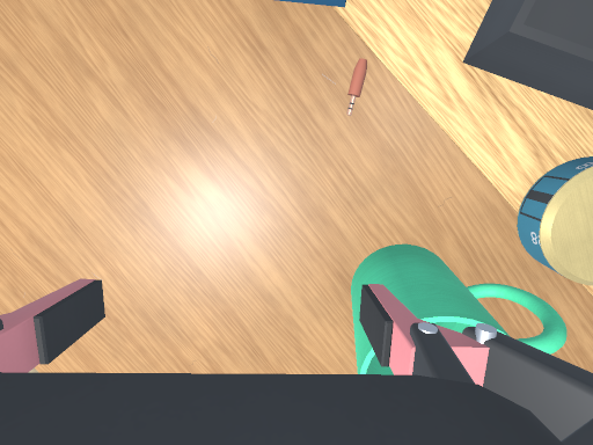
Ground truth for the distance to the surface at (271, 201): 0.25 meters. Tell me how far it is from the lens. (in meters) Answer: 0.25 meters.
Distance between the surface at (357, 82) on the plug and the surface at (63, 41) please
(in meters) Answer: 0.239 meters.
